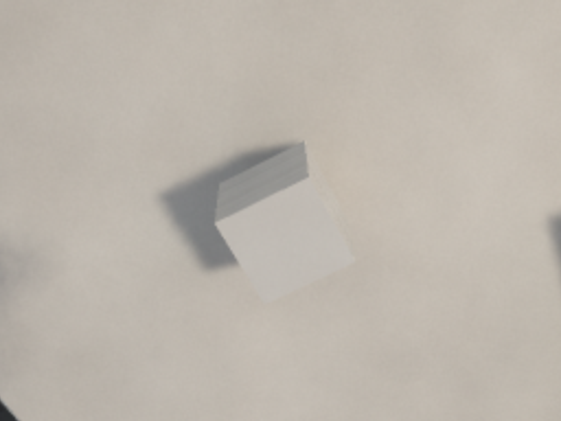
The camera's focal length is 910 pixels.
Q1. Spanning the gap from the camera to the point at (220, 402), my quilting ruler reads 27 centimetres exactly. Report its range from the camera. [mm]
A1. The stated value is 270 mm.

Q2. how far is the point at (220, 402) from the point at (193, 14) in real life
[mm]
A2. It comes to 115 mm.

